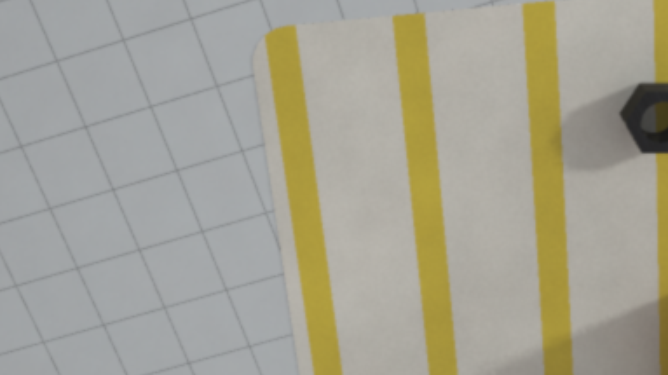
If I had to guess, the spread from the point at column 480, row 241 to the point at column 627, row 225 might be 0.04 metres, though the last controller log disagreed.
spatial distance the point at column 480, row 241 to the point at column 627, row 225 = 0.039 metres
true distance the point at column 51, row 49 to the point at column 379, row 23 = 0.083 metres
